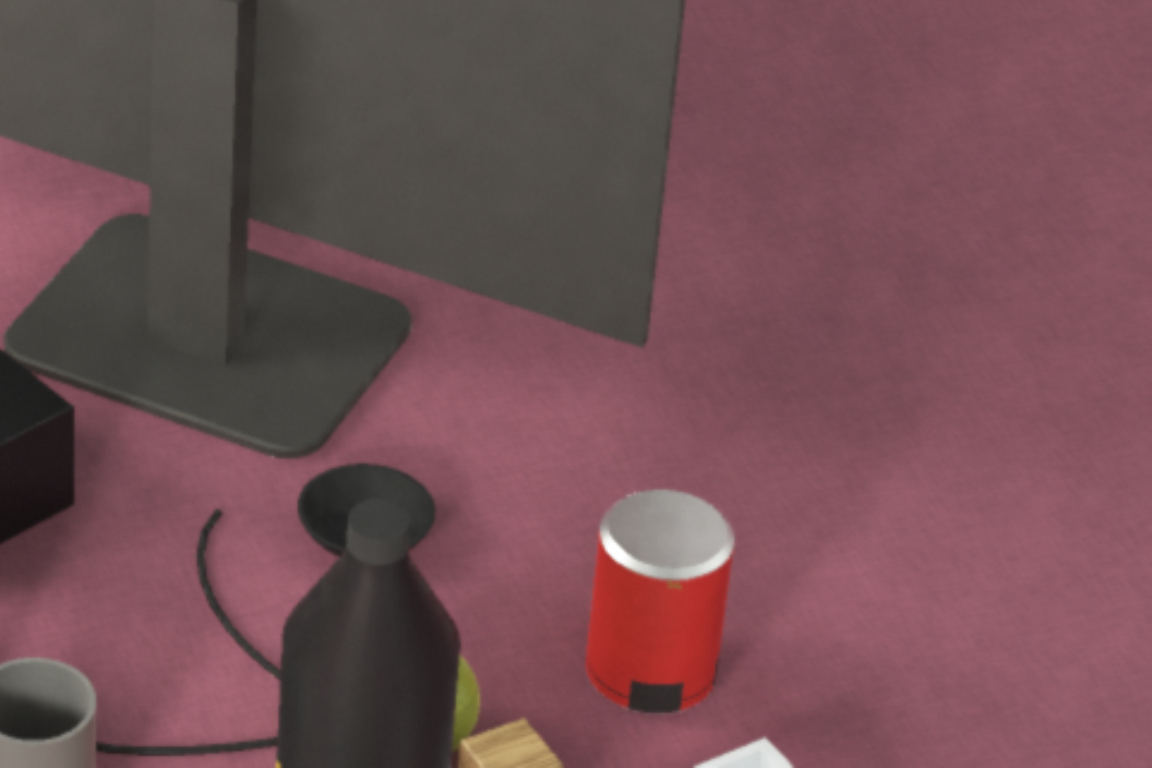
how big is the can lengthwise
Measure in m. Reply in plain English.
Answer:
Along its longest axis, the can measures 0.13 meters.
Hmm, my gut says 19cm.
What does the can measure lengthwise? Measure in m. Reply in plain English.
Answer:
The overall length of the can works out to 0.13 meters.
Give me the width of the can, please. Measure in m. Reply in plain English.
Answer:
The width across the can works out to 0.07 meters.
